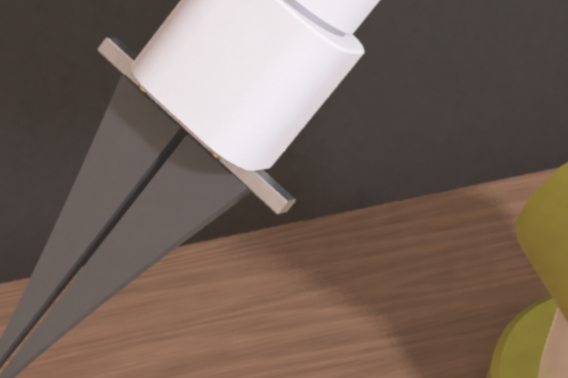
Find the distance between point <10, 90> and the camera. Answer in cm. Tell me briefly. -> In camera coordinates, point <10, 90> has a depth of 85.5 cm.
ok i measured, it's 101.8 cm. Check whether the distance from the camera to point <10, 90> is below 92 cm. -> No
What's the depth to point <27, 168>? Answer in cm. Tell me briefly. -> The distance from the camera to point <27, 168> is 108.7 cm.
